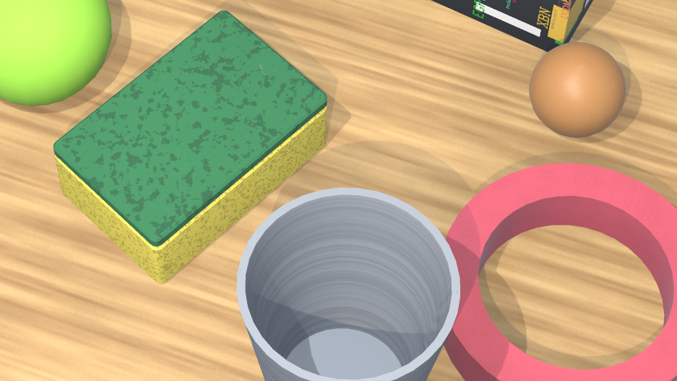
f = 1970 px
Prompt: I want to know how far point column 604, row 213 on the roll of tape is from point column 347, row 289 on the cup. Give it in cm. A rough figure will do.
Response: 11 cm

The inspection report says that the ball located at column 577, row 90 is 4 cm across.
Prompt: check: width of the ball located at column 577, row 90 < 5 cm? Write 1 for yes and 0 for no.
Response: 1

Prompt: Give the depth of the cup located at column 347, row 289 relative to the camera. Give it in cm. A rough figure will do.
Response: 78 cm

